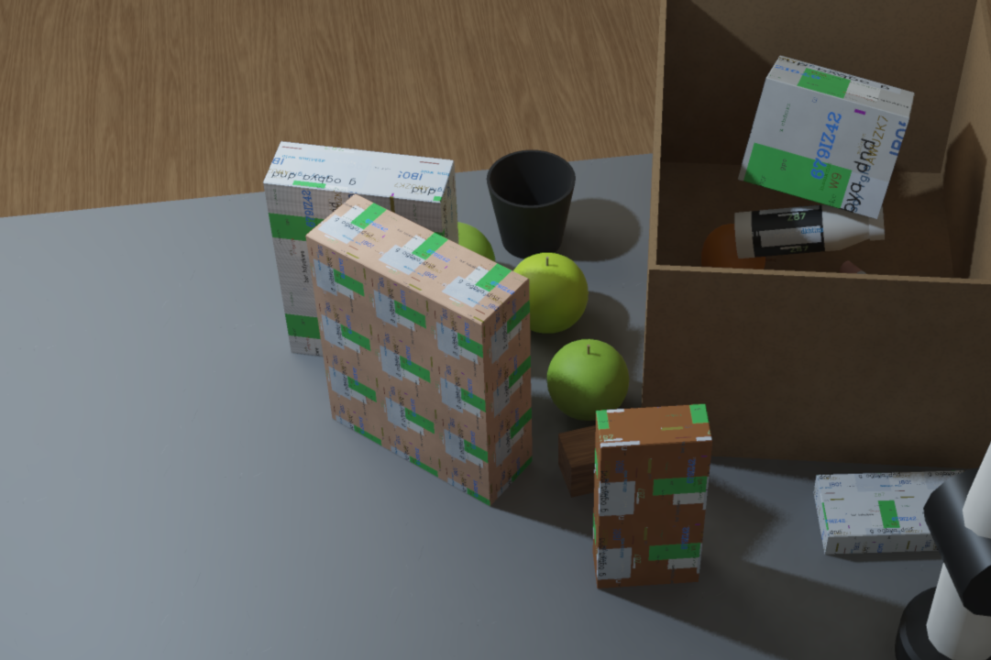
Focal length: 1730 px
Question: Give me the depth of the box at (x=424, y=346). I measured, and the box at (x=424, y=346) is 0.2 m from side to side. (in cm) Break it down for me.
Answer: Real size ≈ 20.0 cm (as stated)
Edges: (314, 295), (530, 403)
Apparent size = √((530 − 314)² + (403 − 295)²) = 241 px
Depth = focal length × real size ÷ apparent size = 1730 × 20.0 ÷ 241 = 143.6 cm
